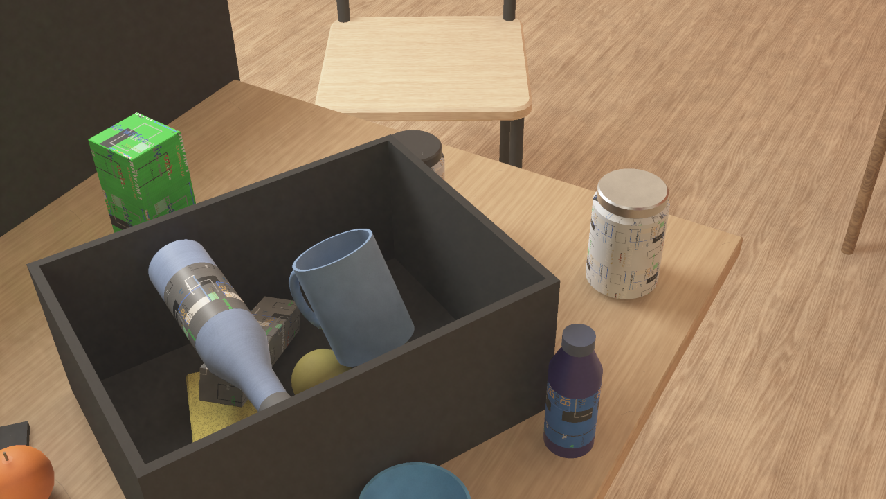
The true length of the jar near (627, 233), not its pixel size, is 6 inches.
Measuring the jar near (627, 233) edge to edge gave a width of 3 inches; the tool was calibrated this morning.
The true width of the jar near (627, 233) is 3 inches.
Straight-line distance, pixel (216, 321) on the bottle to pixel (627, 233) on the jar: 17 inches.
